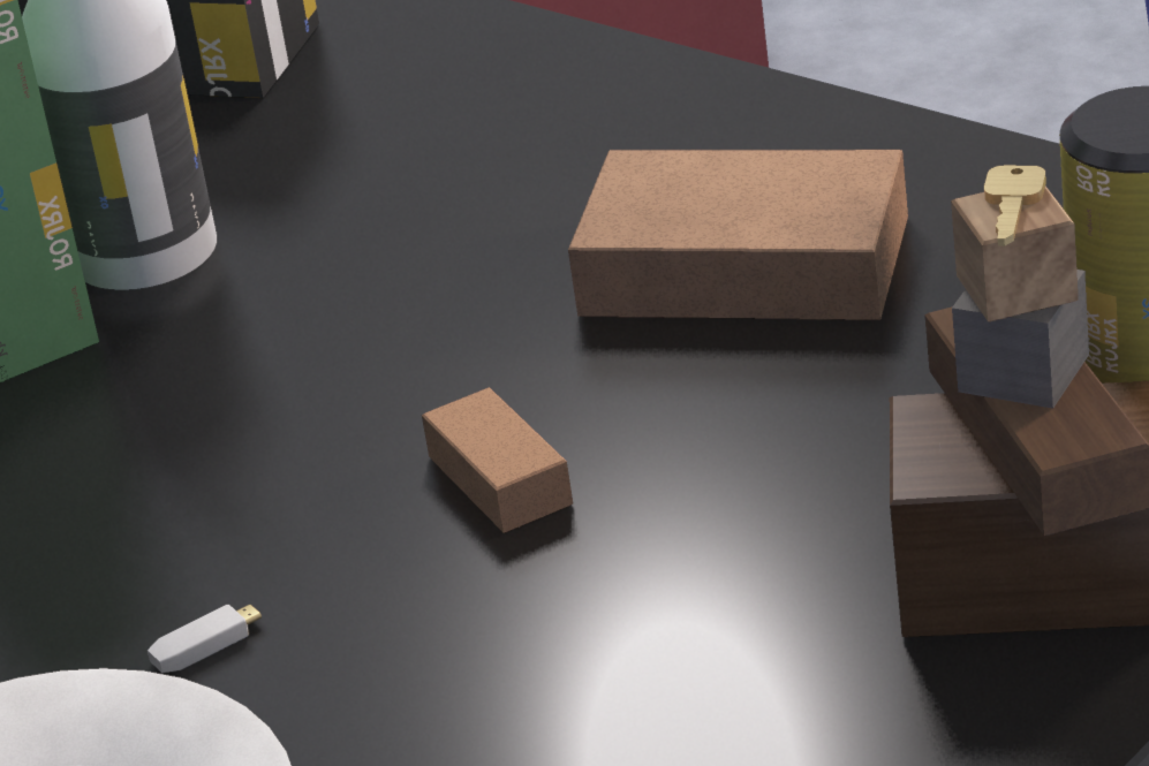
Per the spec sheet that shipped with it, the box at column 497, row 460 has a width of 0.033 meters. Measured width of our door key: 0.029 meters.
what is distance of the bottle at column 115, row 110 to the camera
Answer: ~1.356 meters.
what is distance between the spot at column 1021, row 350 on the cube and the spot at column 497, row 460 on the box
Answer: ~0.218 meters.
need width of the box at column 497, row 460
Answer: 0.033 meters.
